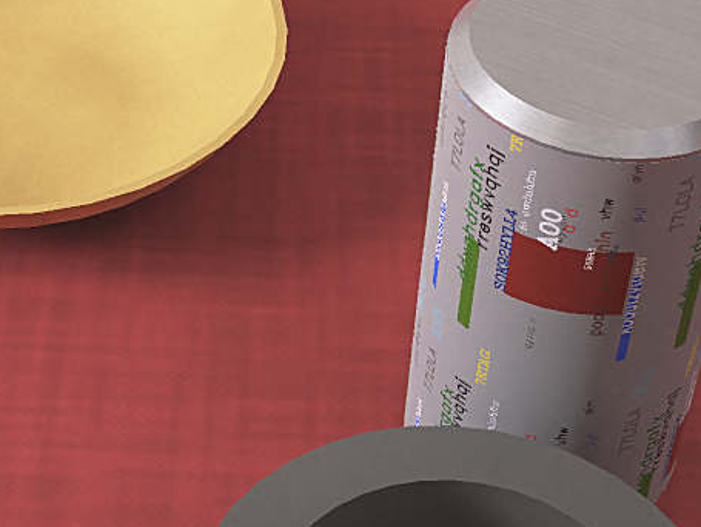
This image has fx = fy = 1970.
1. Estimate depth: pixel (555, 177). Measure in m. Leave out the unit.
0.391
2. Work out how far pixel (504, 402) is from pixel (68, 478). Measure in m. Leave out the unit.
0.109
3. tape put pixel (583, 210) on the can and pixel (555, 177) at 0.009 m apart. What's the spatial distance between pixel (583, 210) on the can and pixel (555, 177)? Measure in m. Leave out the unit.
0.009
